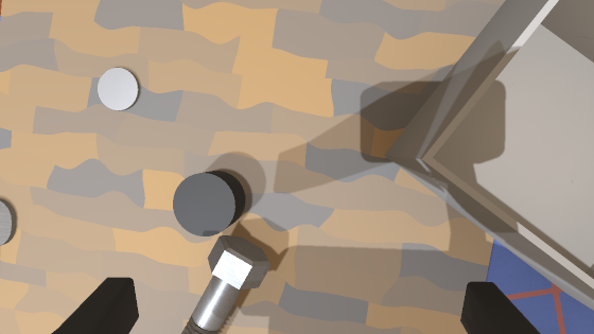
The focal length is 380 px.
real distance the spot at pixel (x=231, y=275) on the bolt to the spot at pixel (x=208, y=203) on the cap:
1.4 inches.
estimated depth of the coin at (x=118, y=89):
7.8 inches.
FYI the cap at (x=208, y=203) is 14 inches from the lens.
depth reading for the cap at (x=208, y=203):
14 inches.
